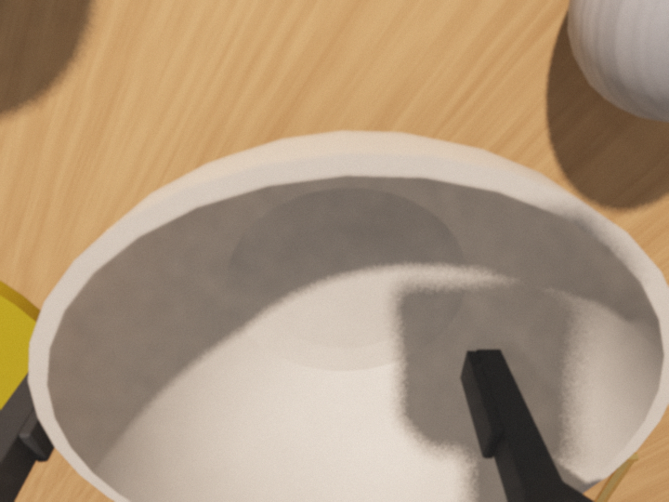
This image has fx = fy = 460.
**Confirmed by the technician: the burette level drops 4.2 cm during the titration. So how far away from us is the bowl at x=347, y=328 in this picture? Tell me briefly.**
It's 13.6 cm away.

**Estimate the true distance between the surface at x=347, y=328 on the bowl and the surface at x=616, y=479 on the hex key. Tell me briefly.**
approx 14.7 cm

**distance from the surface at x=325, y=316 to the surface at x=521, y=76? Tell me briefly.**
Approximately 7.8 cm.

